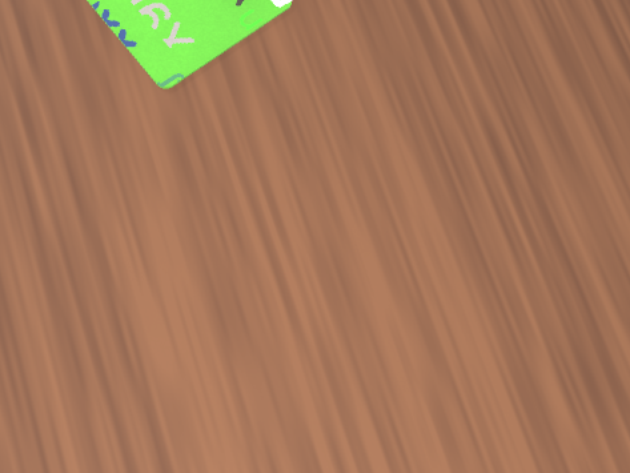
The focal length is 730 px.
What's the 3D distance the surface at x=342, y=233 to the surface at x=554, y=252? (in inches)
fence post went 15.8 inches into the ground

Approx. 2.6 inches.

